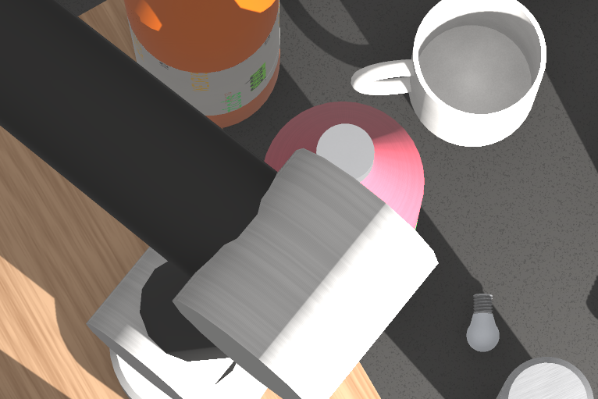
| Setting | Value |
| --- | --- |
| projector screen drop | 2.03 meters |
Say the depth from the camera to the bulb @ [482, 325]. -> 1.89 meters.
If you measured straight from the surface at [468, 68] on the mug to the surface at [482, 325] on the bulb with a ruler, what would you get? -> 0.16 meters.
